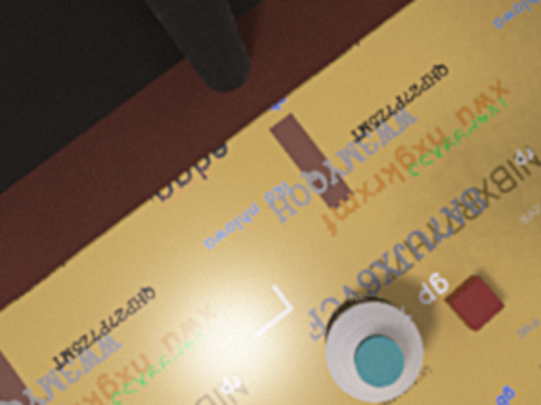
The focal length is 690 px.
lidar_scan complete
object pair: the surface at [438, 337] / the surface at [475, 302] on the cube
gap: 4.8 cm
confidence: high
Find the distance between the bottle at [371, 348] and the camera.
Roughly 41.5 cm.

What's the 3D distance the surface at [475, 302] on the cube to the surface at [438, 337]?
4.8 cm.

